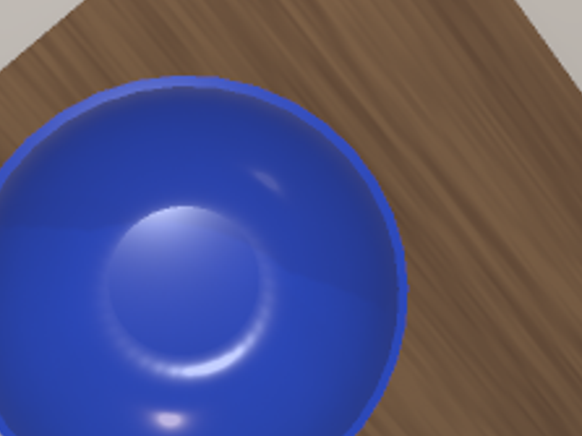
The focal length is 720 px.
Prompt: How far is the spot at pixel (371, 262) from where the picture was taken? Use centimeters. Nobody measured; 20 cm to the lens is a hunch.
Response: Its depth is about 23.7 centimetres.

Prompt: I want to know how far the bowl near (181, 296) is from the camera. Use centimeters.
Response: Looks like 24.9 centimetres.

